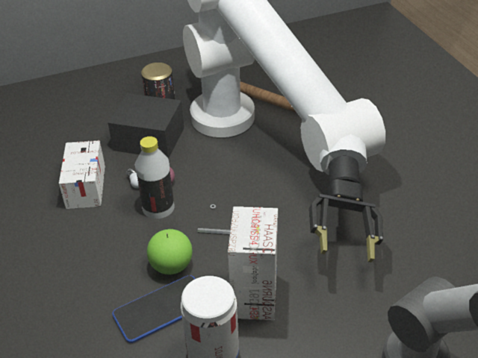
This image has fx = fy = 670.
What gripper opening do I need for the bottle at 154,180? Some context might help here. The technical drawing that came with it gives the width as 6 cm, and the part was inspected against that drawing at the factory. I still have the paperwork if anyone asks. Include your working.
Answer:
True span = 6.0 cm (as stated)
Answer: 6.0 cm
